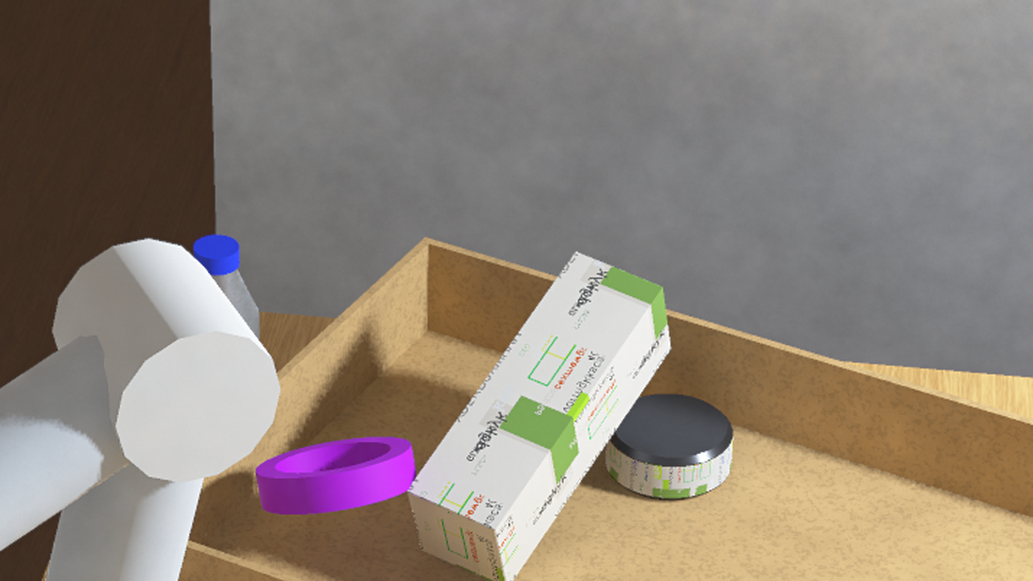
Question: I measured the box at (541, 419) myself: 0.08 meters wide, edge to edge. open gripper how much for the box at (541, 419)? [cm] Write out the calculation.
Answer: Actual size = 8.0 cm (given)
There's nothing to calculate: the width is 8.0 cm.
